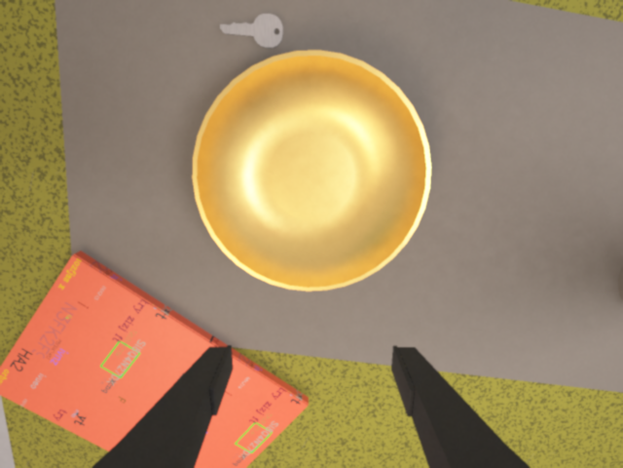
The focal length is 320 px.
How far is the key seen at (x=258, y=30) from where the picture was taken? 22.7 cm
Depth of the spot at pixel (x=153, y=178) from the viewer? 25.8 cm
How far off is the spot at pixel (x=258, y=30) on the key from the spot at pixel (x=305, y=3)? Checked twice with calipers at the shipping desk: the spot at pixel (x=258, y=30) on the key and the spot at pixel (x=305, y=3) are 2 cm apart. 2 cm
